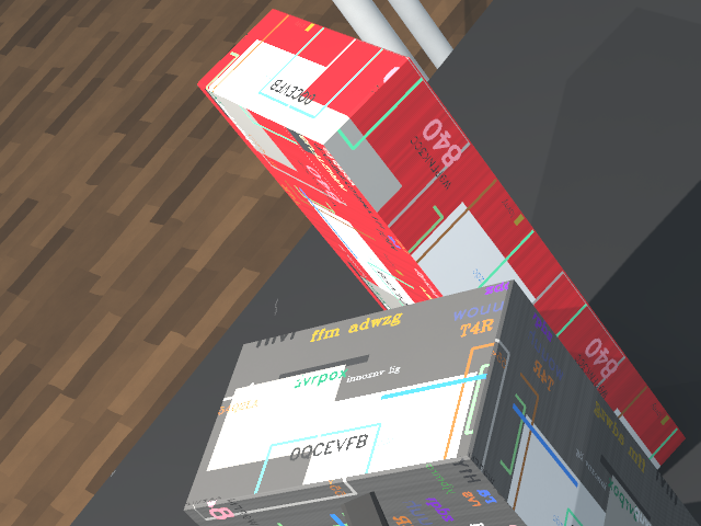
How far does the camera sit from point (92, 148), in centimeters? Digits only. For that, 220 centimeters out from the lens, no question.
220
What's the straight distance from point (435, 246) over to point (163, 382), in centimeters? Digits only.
130
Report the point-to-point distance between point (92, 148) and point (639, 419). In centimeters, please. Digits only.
173
